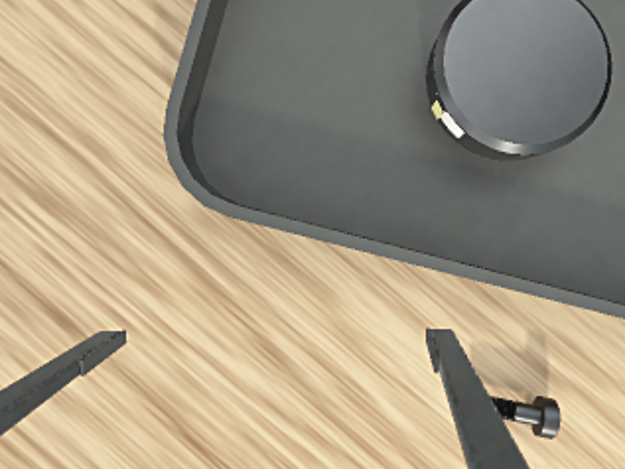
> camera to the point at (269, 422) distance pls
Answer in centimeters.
28.4
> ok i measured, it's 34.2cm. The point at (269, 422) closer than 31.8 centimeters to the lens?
no
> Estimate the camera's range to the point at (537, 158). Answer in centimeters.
31.8
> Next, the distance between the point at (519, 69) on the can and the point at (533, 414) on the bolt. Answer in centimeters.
20.1
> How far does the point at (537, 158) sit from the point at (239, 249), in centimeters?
19.6
